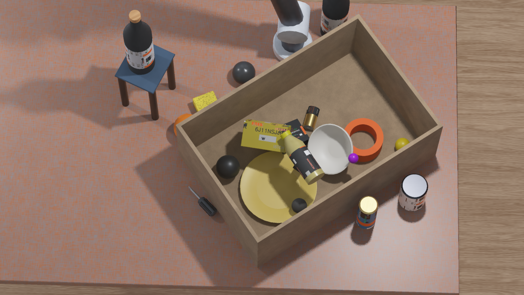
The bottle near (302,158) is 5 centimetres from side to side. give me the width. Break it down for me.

Physical span ≈ 5.0 cm (as stated)
Answer: 5.0 cm
